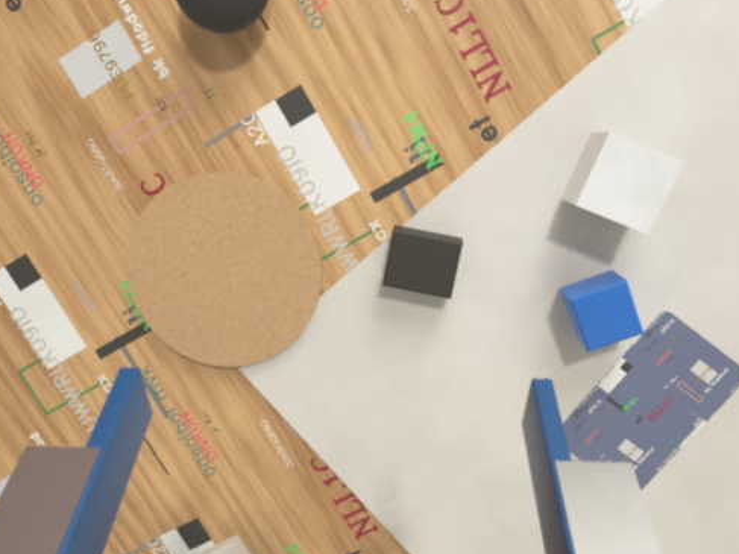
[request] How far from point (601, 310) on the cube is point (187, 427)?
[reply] Around 22.2 cm.
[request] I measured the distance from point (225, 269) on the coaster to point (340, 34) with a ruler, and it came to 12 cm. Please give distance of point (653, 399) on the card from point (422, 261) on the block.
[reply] I get 12.9 cm.
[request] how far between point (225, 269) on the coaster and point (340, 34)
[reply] I get 12 cm.
